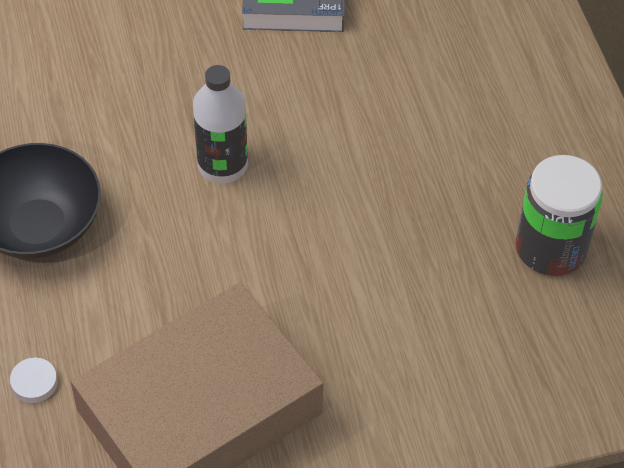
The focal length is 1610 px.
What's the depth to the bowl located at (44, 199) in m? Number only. 2.02
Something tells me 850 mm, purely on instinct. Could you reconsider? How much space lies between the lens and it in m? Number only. 2.02
